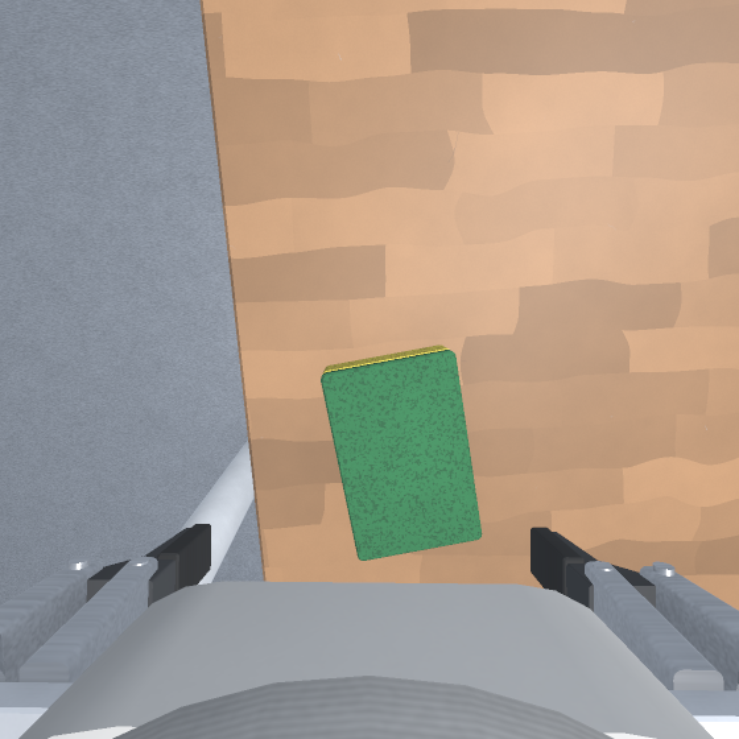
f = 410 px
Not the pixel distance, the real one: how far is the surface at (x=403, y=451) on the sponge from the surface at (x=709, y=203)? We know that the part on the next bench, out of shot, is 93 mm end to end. Around 209 mm
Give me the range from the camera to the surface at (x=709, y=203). Around 219 mm
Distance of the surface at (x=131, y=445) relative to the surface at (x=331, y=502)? Around 1114 mm
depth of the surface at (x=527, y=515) Around 248 mm
